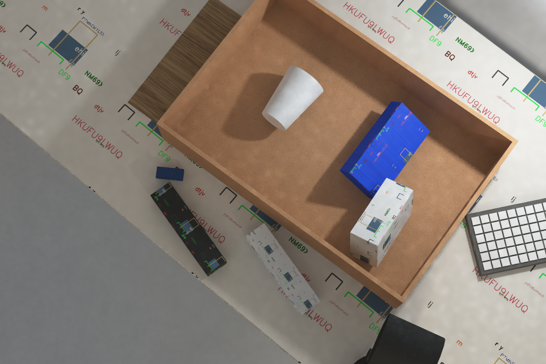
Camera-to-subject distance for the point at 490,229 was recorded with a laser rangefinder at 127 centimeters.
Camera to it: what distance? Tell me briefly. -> That's 127 centimeters.
